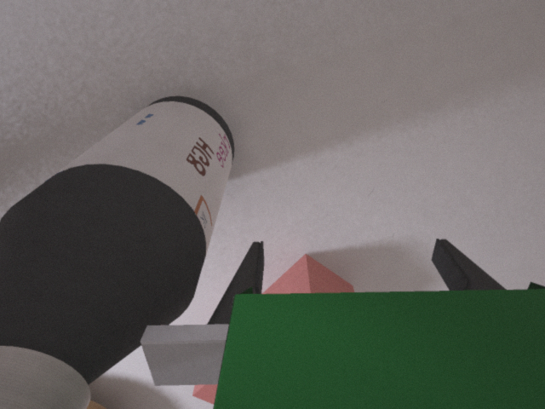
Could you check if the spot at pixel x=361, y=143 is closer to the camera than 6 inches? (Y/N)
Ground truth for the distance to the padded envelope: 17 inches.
N
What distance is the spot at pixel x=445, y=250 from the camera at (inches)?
~5 inches
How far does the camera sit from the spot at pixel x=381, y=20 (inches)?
~7 inches
